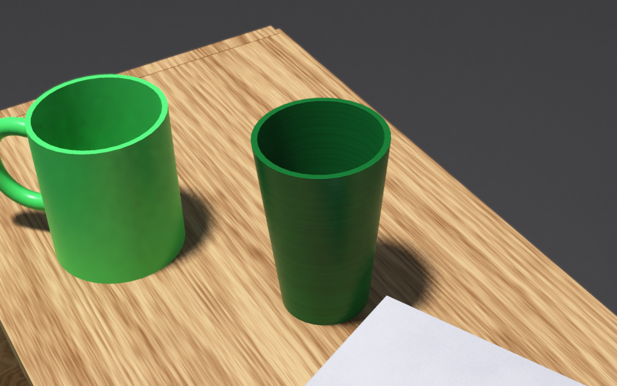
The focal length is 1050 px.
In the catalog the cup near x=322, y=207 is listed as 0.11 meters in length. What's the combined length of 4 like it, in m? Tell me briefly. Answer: That would be 0.44 meters.
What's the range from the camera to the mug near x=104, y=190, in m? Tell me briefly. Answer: The scene depth at the mug near x=104, y=190 is 0.51 meters.
